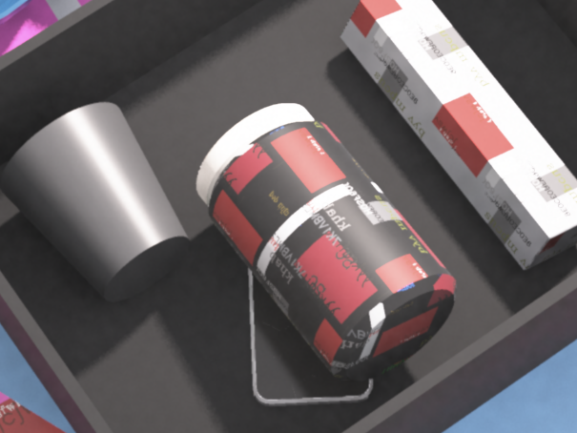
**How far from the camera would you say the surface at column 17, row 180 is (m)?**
1.32 m

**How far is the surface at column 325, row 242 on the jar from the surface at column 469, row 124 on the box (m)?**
0.14 m

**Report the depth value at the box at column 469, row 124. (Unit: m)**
1.34 m

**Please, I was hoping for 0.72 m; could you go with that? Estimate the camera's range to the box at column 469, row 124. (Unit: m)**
1.34 m

